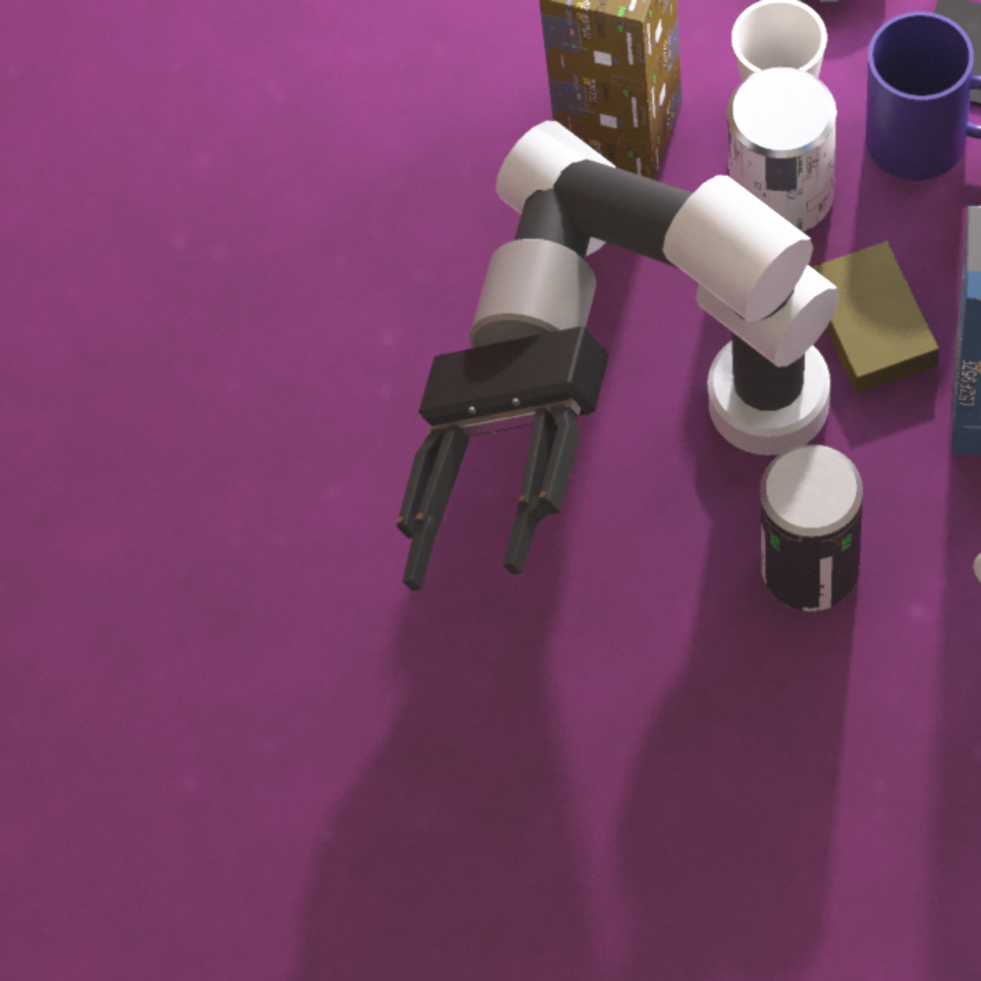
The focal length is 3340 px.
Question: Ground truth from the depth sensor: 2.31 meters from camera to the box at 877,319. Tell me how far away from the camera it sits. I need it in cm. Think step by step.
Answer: Depth = 231.0 cm (as stated)
So the depth is 231.0 cm.
